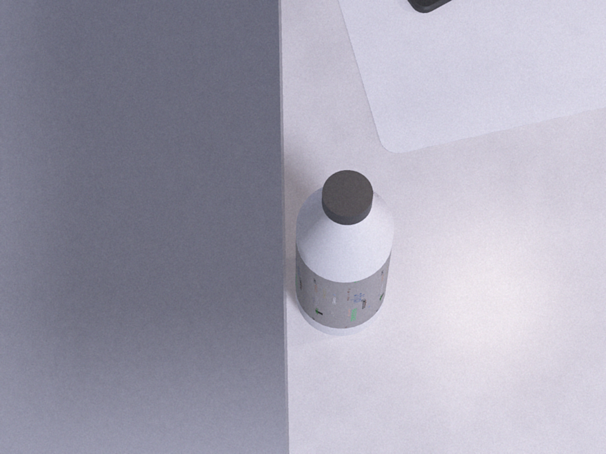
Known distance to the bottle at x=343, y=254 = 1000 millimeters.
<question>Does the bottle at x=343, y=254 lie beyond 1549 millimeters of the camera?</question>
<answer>No.</answer>
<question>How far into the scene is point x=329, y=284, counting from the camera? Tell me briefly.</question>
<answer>In camera coordinates, point x=329, y=284 has a depth of 1030 millimeters.</answer>
